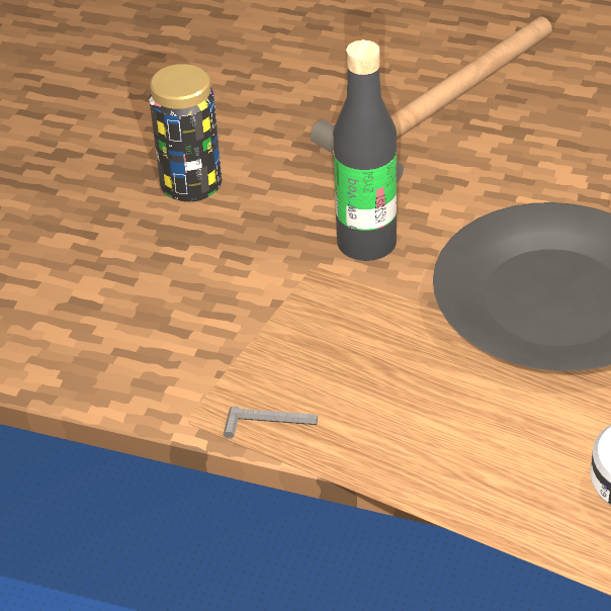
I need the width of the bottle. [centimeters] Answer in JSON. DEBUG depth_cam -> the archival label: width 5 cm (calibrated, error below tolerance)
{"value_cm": 6}
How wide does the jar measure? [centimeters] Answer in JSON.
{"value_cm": 6}
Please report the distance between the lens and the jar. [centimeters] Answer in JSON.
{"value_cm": 163}
